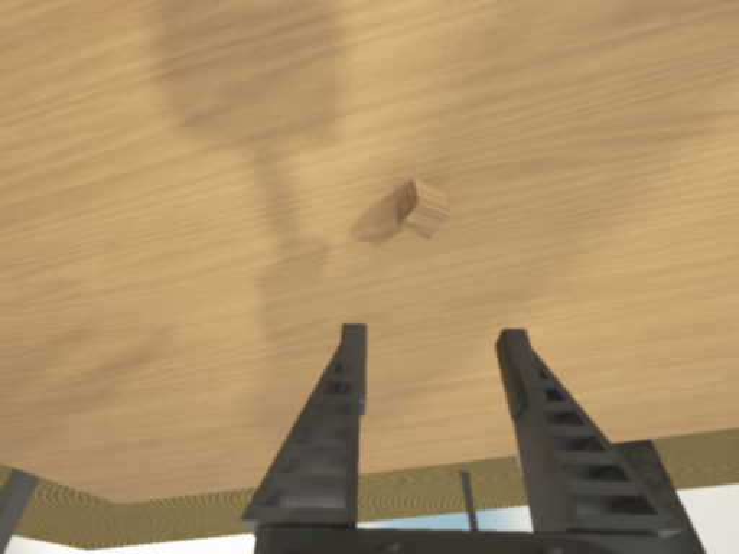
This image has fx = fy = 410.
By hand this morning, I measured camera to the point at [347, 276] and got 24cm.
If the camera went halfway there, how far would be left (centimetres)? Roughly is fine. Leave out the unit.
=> 12
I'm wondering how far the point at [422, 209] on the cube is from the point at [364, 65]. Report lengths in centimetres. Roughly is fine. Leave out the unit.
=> 6
